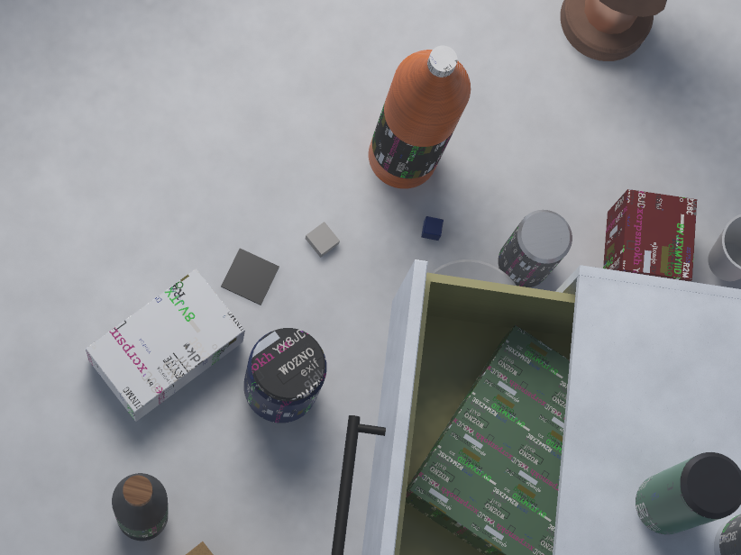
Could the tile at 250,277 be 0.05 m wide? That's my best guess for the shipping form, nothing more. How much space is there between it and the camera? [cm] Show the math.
Actual span ≈ 5.4 cm
Edges: (229, 267), (270, 285)
Span in the image = sqrt((270 - 229)^2 + (285 - 267)^2) = 45 px
Focal length ≈ 1560 px
Distance from the camera = focal length * actual span / span in the image = 1560 * 5.4 / 45 = 187.2 cm
